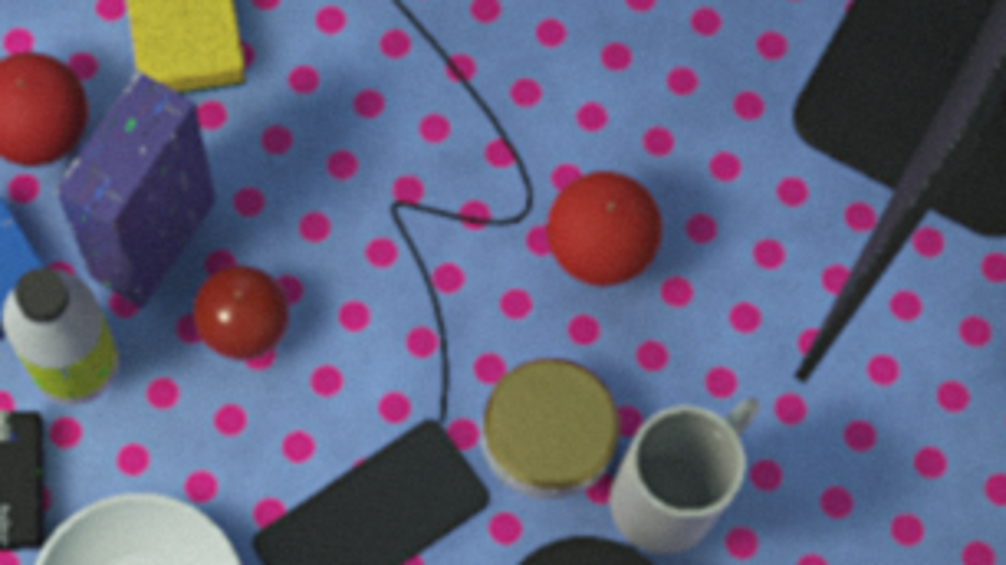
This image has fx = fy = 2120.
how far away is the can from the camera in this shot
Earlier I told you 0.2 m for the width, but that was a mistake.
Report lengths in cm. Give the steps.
Real size ~ 8.3 cm
Endpoints: (481, 428), (616, 428)
Size in pixels = 616 - 481 = 135 px
Distance from the camera = focal length * real size / size in pixels = 2120 * 8.3 / 135 = 130.3 cm
